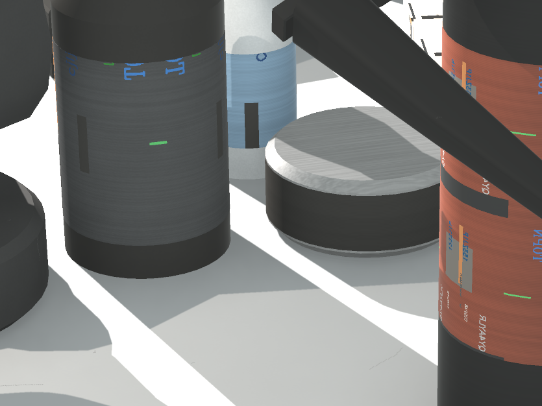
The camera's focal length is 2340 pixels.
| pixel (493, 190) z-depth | 0.778 meters |
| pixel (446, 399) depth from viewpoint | 0.832 meters |
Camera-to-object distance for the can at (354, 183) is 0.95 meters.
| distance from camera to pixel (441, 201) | 0.81 meters |
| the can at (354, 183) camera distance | 0.95 meters |
